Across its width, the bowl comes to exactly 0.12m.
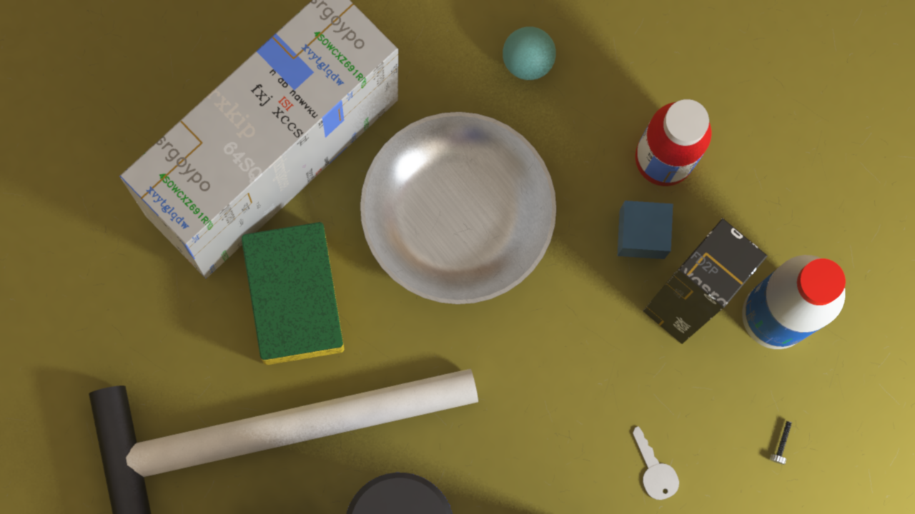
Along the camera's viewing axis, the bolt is 1.24m out.
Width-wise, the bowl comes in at 0.12m.
